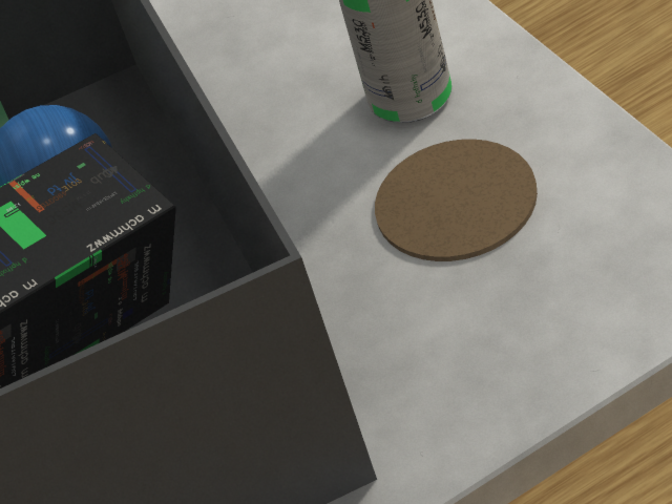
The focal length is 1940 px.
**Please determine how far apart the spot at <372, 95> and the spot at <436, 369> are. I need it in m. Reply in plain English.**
~0.207 m

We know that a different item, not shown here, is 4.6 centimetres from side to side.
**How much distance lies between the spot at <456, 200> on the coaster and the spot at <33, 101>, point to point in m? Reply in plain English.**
~0.309 m

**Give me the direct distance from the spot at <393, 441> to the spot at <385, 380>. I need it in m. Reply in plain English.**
My estimate is 0.042 m.

